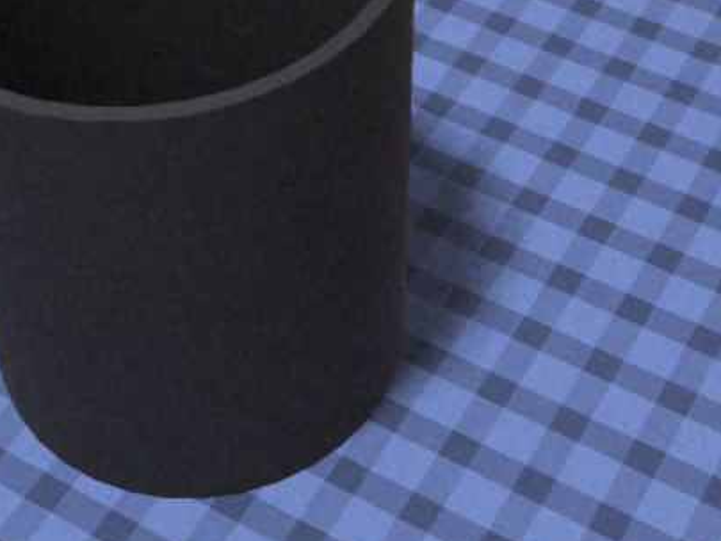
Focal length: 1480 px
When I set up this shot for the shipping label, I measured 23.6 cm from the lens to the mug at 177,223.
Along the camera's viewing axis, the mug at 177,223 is 23.6 cm out.
